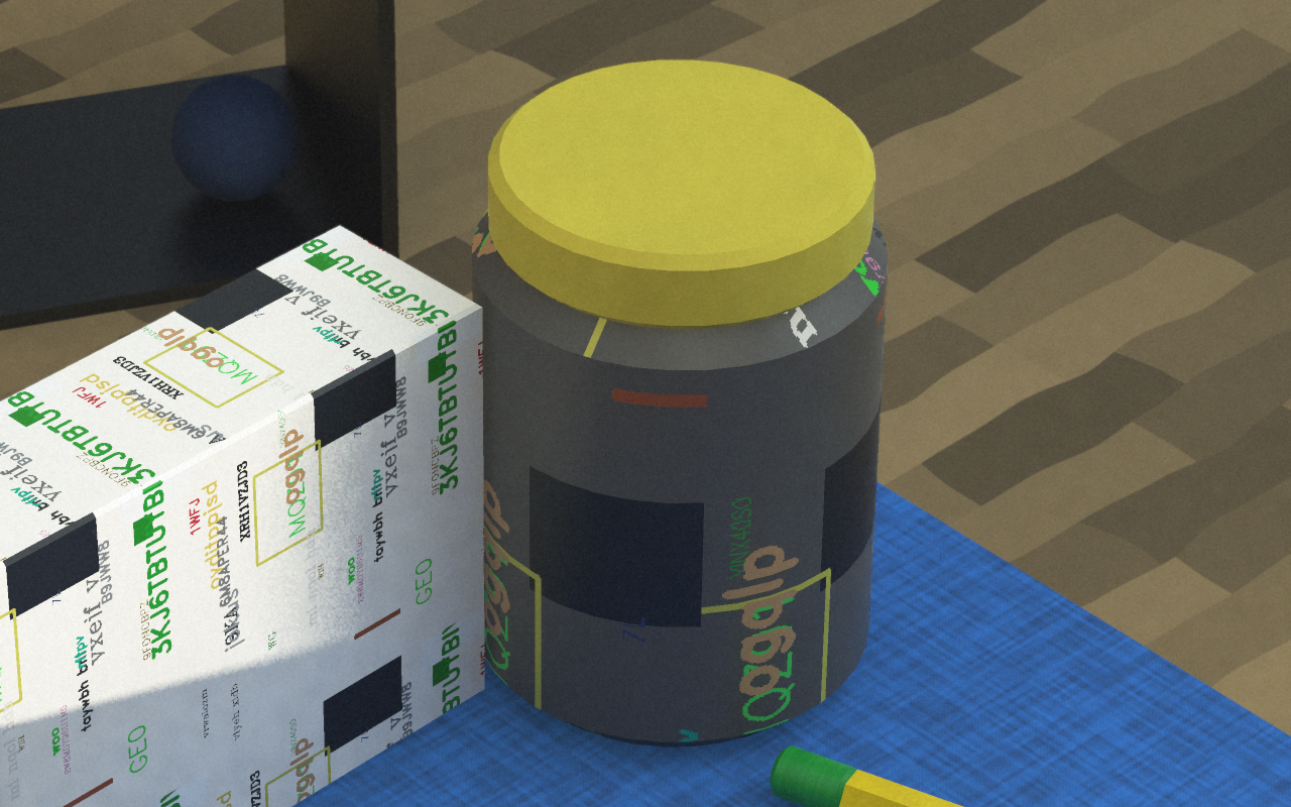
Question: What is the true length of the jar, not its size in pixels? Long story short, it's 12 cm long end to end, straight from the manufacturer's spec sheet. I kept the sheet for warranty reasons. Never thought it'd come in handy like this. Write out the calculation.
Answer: True size = 12.0 cm (as stated)
Answer: 12.0 cm
